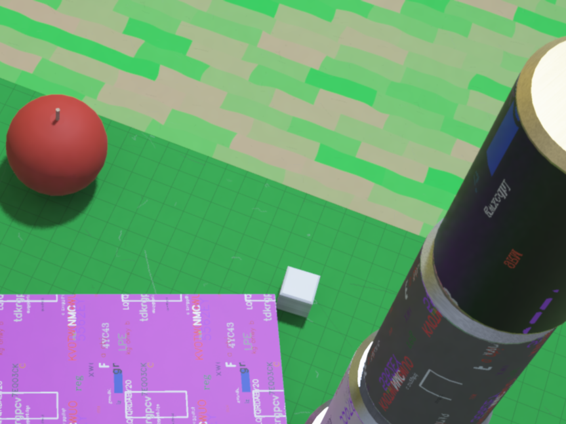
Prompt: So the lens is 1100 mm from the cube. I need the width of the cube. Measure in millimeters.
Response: 27

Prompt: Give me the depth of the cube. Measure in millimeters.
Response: 1100

